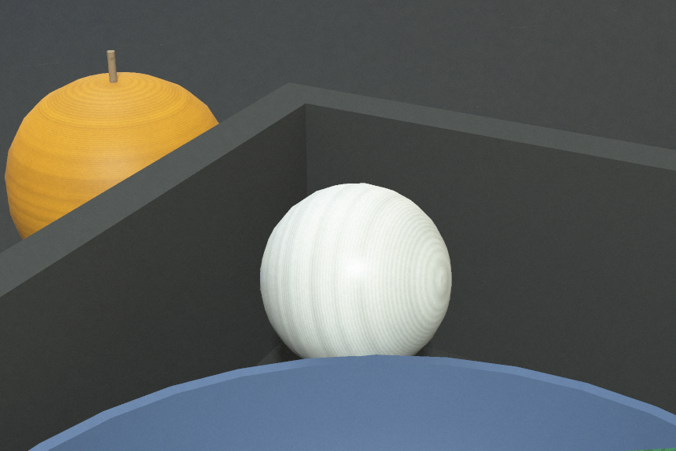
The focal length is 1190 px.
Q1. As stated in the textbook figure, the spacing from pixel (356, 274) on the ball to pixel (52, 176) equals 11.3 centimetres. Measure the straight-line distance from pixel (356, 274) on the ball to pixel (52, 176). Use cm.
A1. 11.3 centimetres

